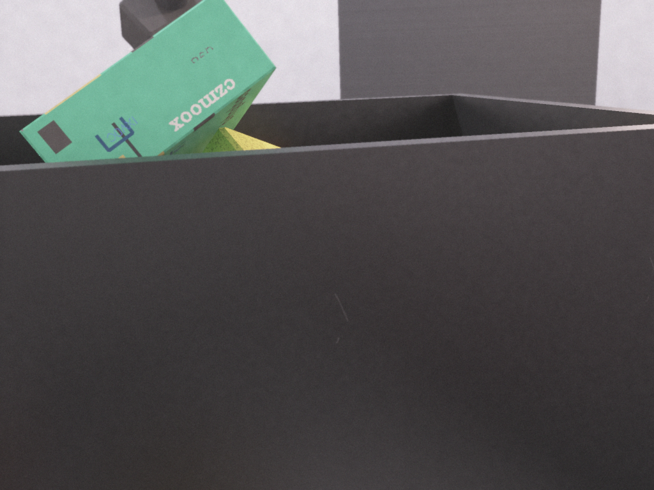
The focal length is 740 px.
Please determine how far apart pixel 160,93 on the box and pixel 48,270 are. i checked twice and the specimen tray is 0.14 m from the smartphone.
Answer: About 0.09 m.
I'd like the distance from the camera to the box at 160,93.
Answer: About 0.276 m.
